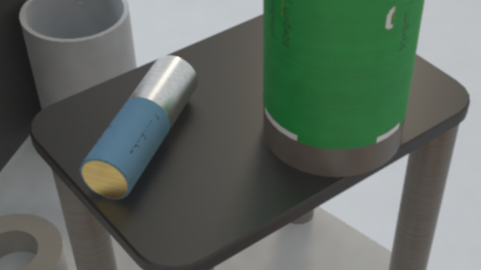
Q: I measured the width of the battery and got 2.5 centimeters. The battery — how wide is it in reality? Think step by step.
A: Physical size ≈ 2.5 cm (given)
There's nothing to calculate: the width is 2.5 cm.
